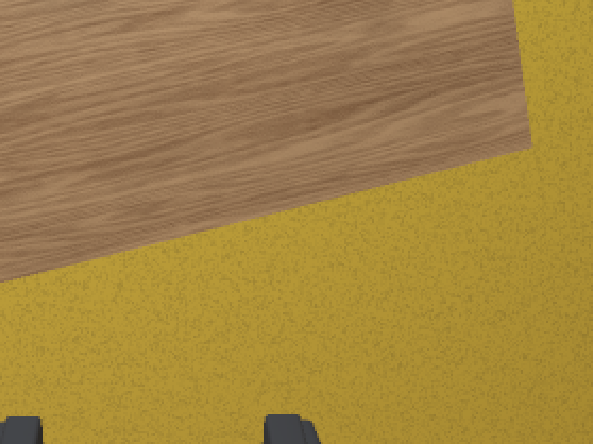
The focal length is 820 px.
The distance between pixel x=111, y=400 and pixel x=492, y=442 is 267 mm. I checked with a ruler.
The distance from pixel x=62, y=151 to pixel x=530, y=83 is 303 mm.
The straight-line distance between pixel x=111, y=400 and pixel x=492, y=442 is 267 mm.
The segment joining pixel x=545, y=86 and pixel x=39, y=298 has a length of 350 mm.
